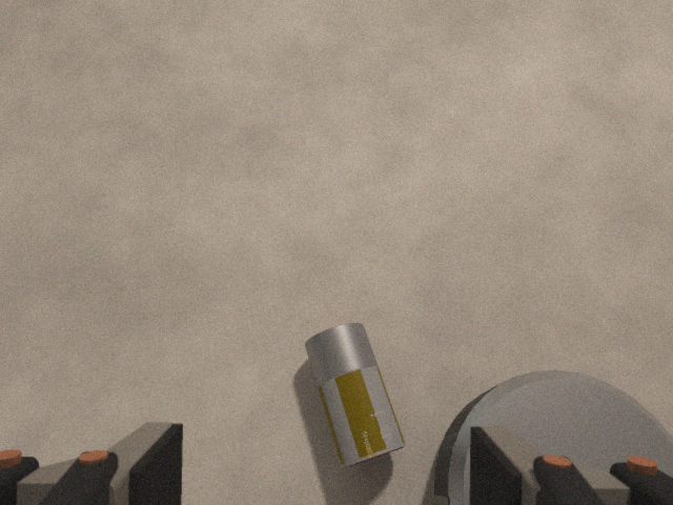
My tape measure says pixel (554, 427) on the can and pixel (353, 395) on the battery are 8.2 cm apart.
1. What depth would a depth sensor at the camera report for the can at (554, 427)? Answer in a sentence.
That's 19.7 cm.
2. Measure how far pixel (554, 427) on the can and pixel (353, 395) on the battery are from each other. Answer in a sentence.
No need to estimate: it's 8.2 cm.
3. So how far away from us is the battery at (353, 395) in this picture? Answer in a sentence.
That's 21.2 cm.
